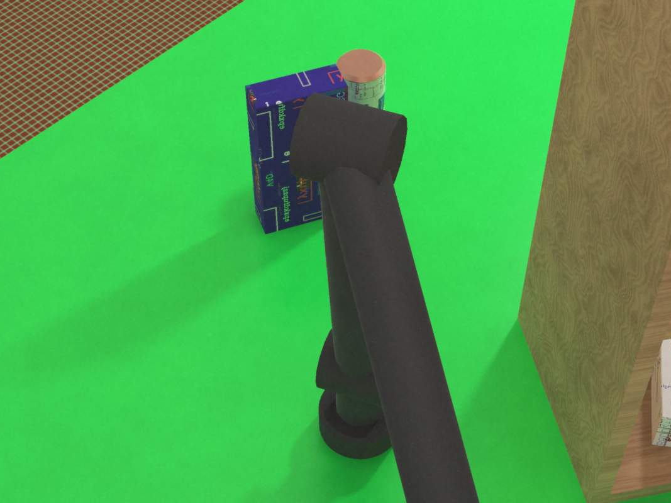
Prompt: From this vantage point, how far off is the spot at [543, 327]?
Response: Approx. 1.15 meters.

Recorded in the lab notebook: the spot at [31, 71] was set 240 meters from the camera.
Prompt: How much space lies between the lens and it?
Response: I think there's been a mix-up: it looks like 2.71 meters, not 240 meters.

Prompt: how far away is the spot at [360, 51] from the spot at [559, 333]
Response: Approx. 0.39 meters.

